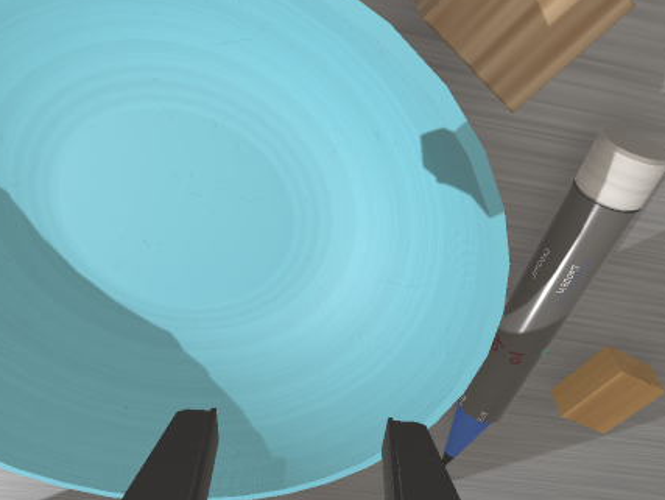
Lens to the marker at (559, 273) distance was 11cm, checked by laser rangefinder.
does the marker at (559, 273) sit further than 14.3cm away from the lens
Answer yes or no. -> No.
